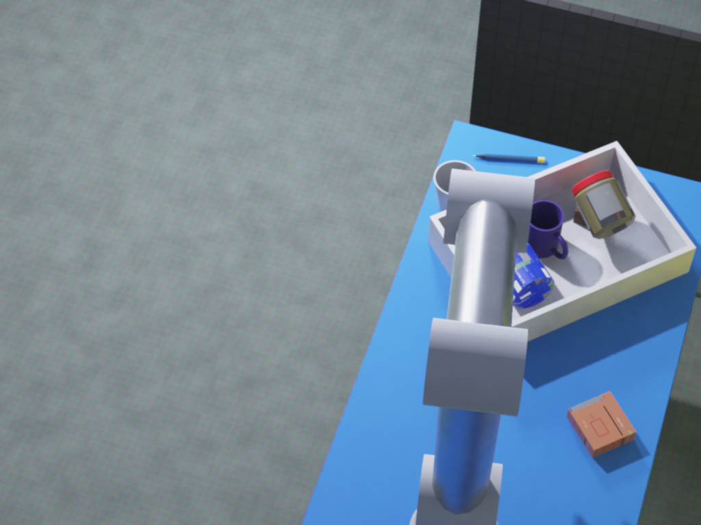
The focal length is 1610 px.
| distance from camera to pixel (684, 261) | 9 feet. |
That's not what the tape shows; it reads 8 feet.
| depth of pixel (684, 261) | 8 feet. |
